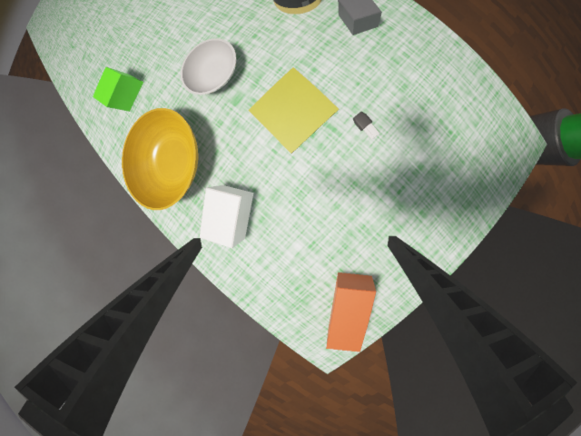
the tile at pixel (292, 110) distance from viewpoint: 10.8in
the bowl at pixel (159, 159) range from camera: 12.6in
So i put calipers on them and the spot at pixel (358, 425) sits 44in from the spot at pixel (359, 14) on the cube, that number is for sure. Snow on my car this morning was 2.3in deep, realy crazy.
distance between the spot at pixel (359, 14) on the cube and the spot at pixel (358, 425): 44in
